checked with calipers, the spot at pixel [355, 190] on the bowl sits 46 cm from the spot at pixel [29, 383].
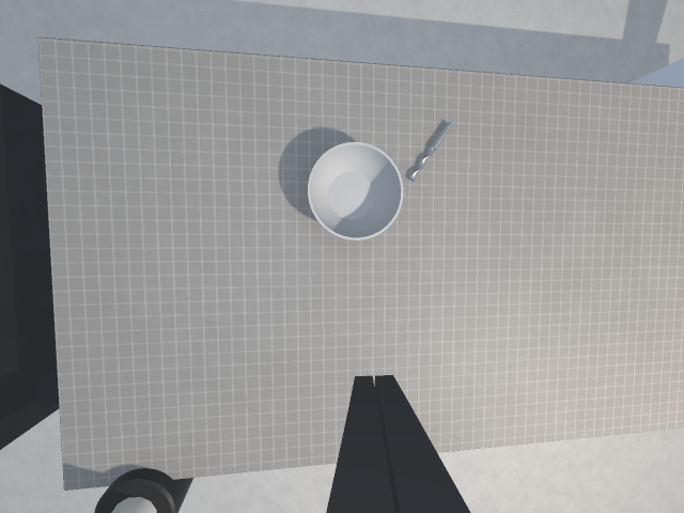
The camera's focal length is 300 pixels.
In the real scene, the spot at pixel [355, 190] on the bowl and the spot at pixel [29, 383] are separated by 46 cm, point to point.
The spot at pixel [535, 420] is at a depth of 33.3 cm.
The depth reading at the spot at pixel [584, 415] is 34.1 cm.
